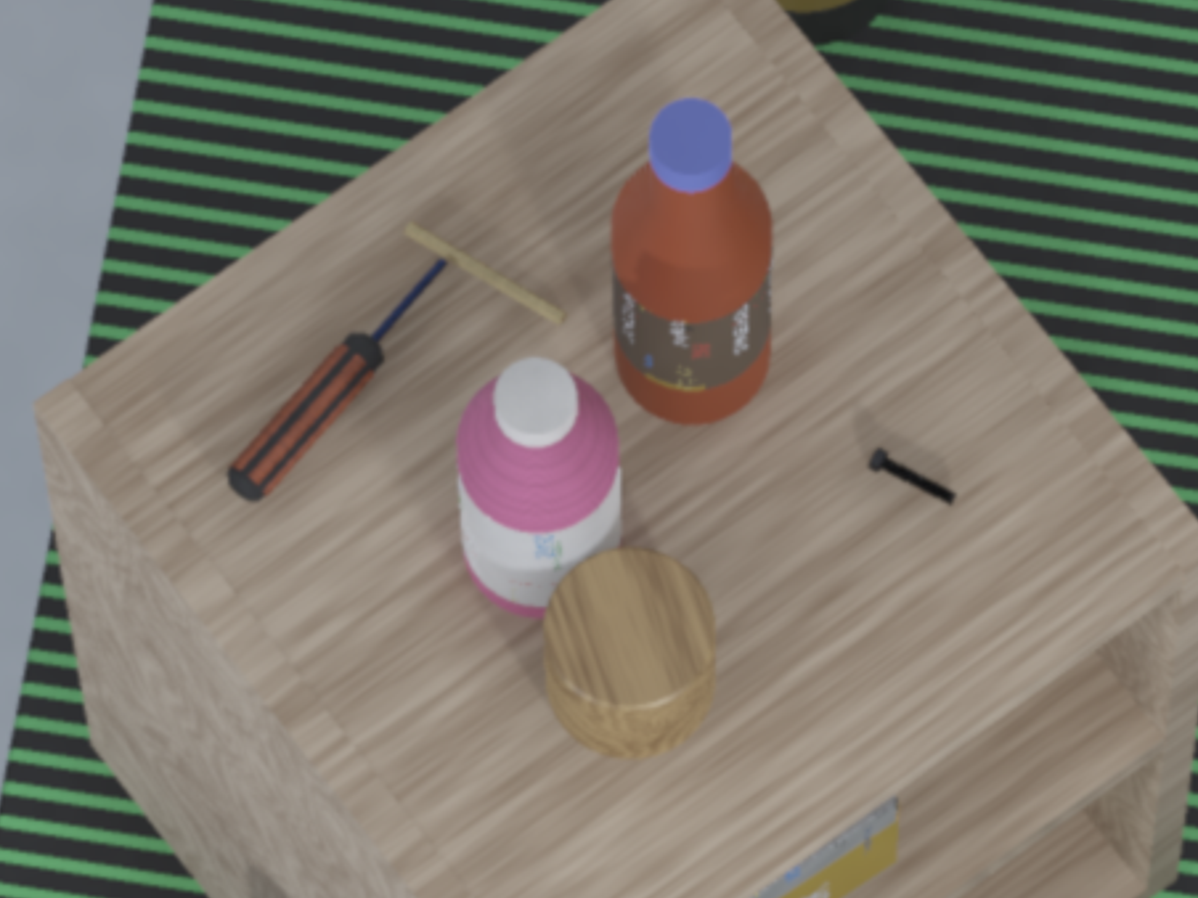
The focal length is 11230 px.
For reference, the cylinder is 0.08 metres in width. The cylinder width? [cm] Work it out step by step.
Actual span ≈ 8.0 cm (your figure)
So the width is 8.0 cm.
